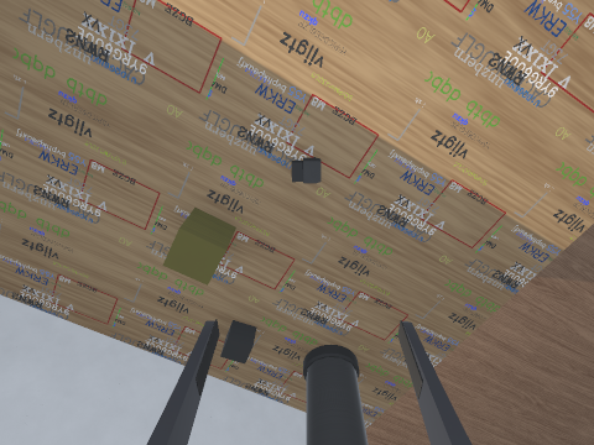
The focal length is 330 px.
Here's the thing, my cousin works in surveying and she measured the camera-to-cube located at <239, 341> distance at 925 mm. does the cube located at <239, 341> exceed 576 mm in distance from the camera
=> yes
